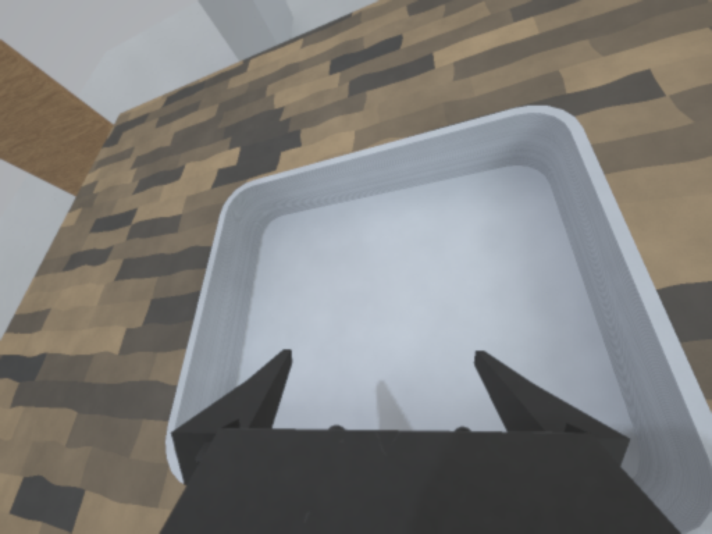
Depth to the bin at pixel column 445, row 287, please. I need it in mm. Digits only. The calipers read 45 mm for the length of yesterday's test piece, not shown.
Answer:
230
